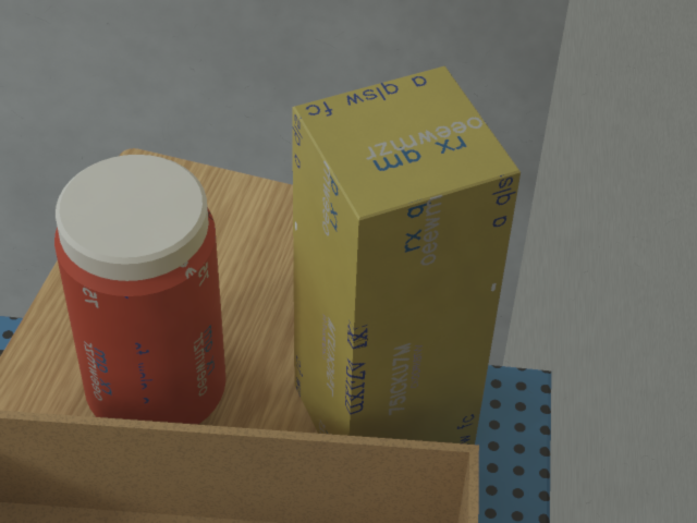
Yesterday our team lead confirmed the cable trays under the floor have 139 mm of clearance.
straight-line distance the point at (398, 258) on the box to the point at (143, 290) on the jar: 120 mm.
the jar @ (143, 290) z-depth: 595 mm.
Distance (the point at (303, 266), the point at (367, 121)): 92 mm.
